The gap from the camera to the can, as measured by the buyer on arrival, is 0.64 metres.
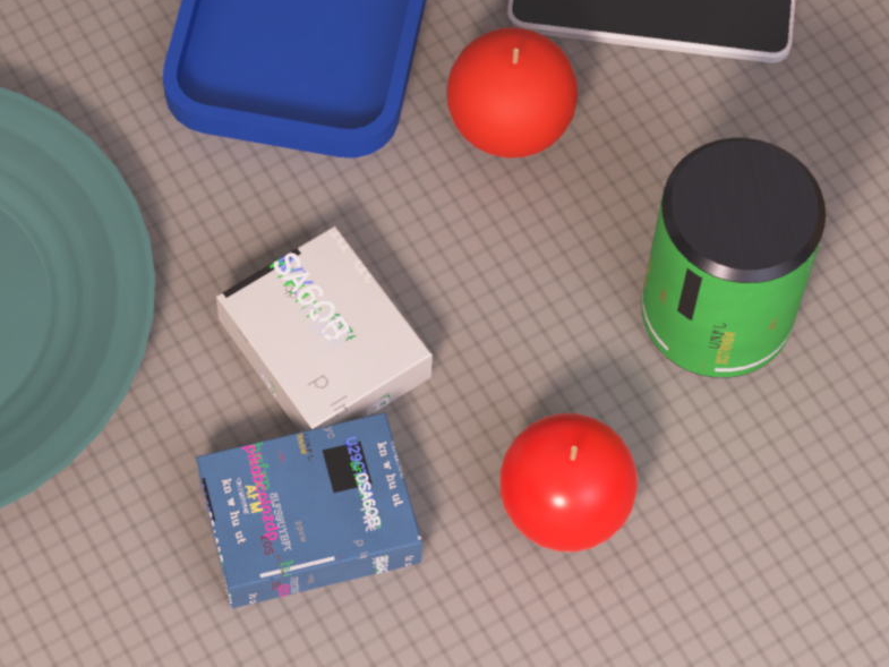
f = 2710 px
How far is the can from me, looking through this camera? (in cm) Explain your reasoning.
Depth = 64.0 cm (your figure)
Answer: 64.0 cm
